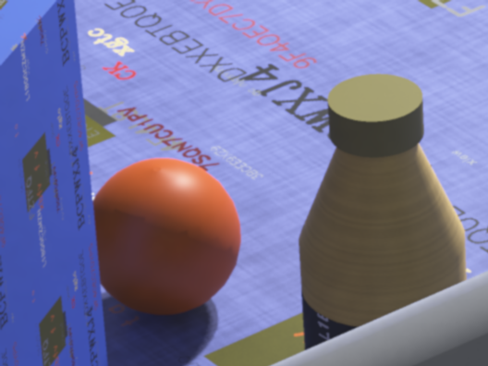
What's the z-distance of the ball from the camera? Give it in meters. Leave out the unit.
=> 1.51
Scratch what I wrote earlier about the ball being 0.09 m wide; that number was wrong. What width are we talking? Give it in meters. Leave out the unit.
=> 0.05
